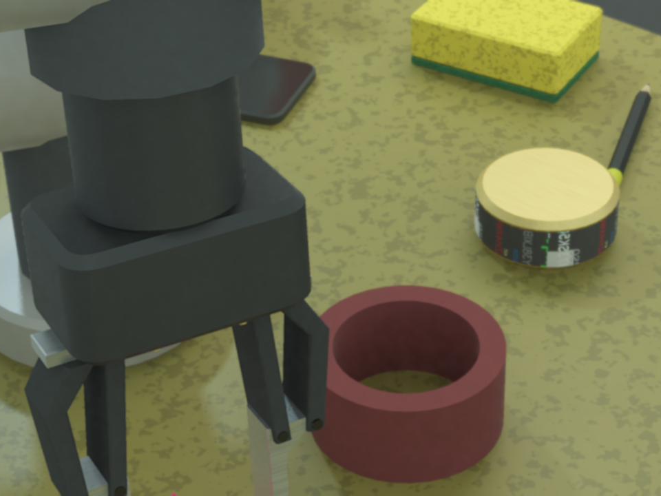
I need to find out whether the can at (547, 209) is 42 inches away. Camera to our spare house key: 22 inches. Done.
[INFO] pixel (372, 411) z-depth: 35.7 inches
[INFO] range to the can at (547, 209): 41.9 inches
